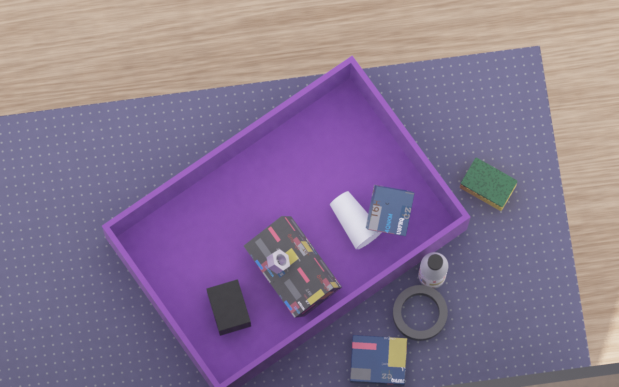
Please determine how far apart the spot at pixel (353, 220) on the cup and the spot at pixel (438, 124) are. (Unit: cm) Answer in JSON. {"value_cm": 28}
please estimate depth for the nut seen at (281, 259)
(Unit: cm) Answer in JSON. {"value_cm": 539}
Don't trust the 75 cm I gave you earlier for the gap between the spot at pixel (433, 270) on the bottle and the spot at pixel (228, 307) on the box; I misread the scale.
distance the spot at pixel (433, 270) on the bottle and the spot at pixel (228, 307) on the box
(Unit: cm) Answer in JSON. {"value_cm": 41}
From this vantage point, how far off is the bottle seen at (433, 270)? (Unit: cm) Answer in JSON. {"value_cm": 534}
